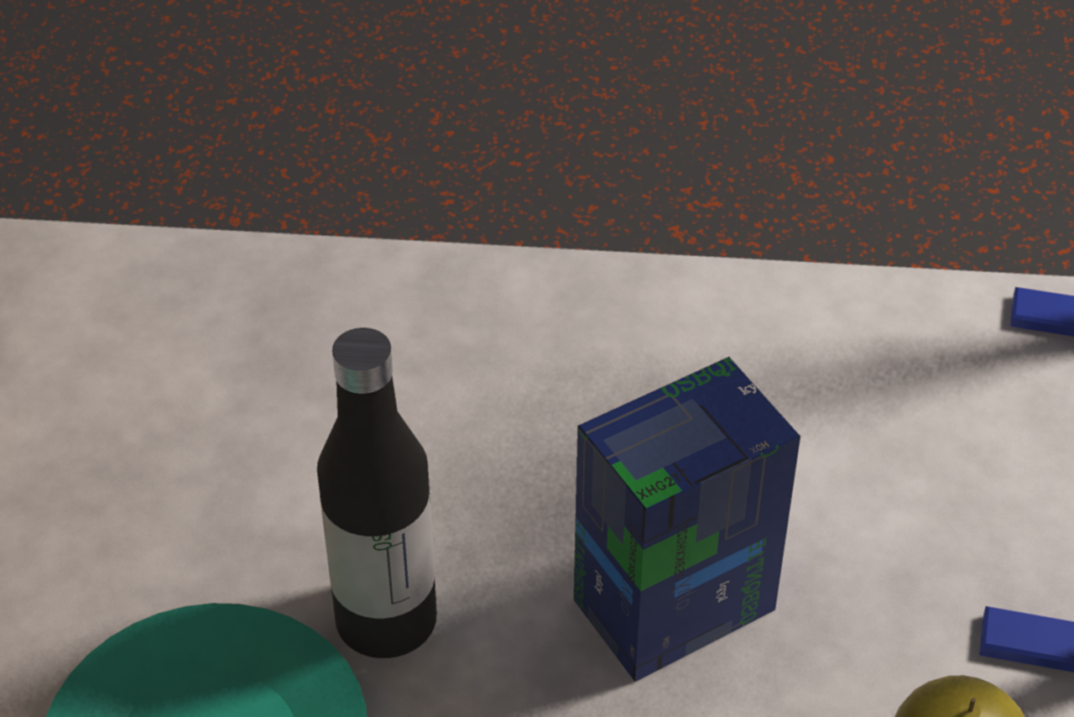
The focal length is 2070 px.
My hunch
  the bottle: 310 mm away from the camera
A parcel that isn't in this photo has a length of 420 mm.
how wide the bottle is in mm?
59 mm.
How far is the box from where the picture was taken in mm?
1090 mm.
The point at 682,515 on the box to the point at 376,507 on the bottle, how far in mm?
162 mm.
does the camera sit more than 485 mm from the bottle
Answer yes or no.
Yes.
